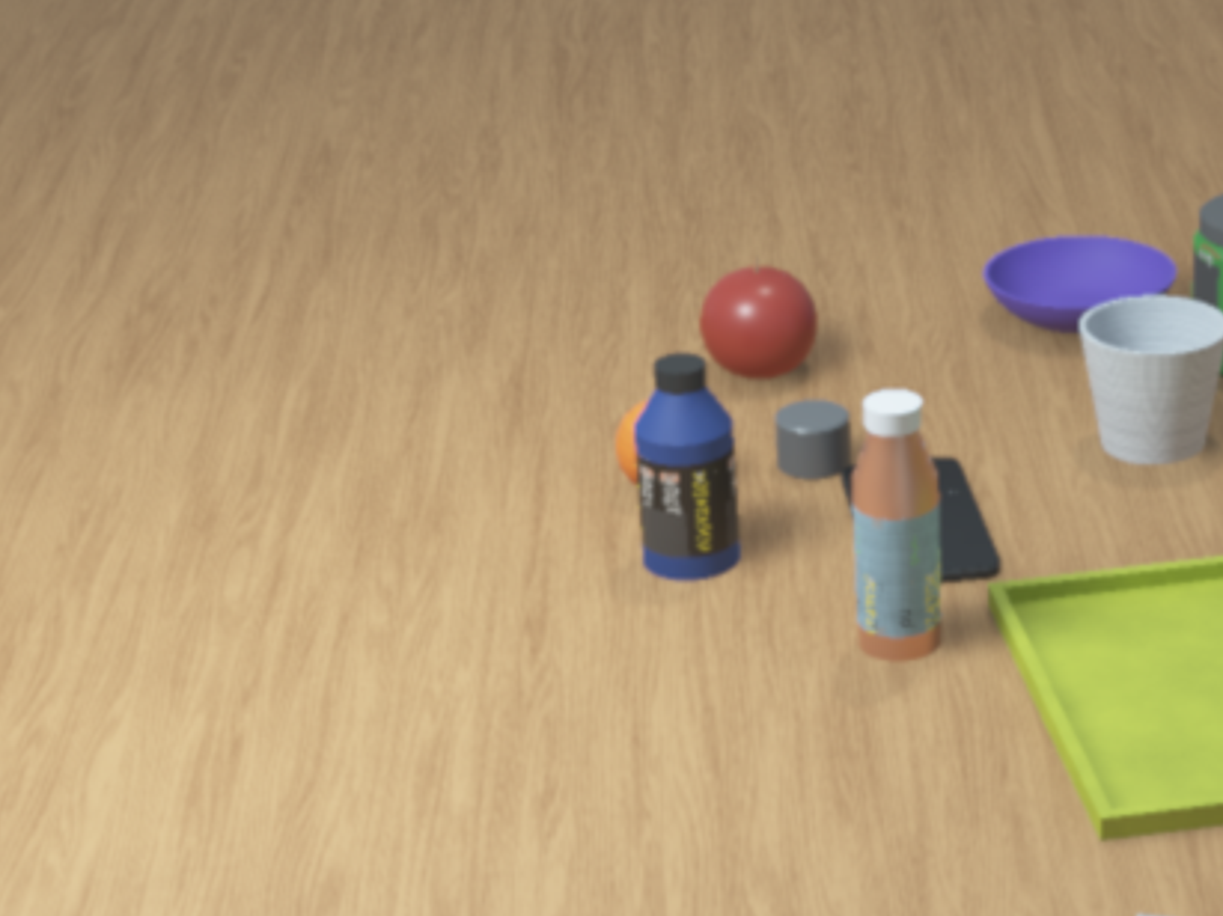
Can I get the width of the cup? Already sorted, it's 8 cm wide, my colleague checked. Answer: 8 cm
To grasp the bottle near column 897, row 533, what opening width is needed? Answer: 5 cm
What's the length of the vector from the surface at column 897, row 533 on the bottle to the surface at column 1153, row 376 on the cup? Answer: 29 cm
